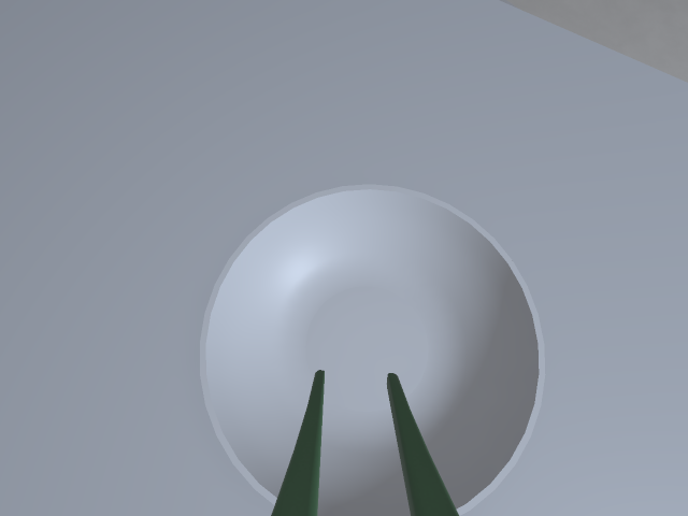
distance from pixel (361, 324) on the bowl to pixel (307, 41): 198 mm
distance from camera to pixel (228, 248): 252 mm
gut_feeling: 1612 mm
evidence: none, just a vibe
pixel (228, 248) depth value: 252 mm
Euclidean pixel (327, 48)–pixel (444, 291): 184 mm
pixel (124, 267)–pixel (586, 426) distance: 278 mm
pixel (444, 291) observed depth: 239 mm
